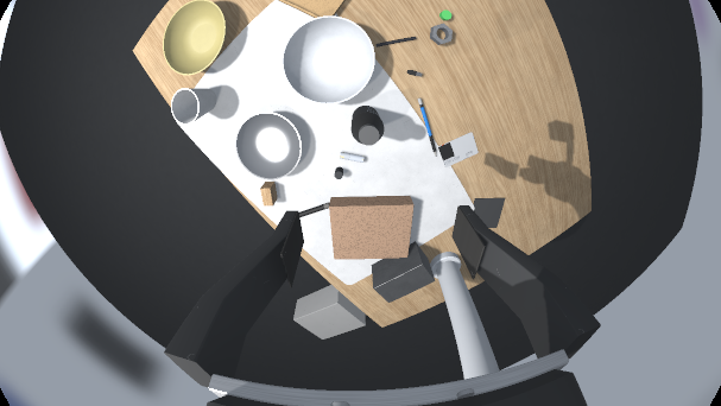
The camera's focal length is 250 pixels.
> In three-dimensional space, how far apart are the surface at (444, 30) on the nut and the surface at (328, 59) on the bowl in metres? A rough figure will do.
0.23
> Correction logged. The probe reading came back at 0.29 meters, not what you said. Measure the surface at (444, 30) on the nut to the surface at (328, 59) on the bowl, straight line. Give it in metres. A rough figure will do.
0.29
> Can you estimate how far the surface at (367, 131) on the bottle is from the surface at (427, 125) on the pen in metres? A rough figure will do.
0.24
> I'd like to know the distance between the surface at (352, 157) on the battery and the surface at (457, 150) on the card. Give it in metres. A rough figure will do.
0.29
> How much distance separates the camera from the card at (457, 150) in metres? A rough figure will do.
0.64
